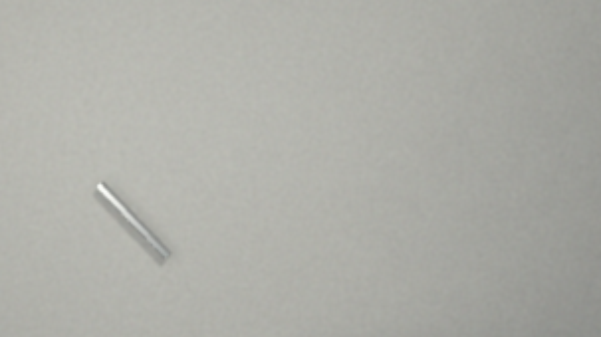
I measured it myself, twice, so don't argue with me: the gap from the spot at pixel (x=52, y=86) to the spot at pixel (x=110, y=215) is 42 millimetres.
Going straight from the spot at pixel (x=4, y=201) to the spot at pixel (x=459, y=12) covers 144 millimetres.
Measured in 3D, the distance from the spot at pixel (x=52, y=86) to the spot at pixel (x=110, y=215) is 42 millimetres.
